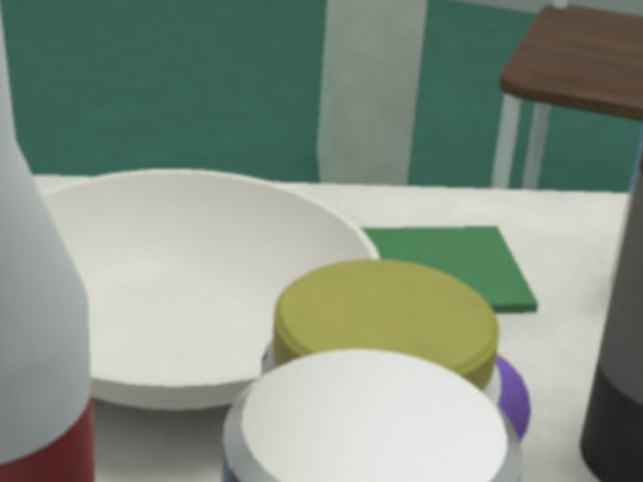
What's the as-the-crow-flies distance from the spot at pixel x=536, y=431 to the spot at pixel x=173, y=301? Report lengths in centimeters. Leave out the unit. 16
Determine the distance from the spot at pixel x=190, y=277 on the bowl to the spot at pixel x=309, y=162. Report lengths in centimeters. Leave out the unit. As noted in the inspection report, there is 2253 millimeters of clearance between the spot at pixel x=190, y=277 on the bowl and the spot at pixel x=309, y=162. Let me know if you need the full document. 225.3
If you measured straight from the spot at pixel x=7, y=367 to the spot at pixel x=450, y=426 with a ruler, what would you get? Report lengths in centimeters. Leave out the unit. 9.7
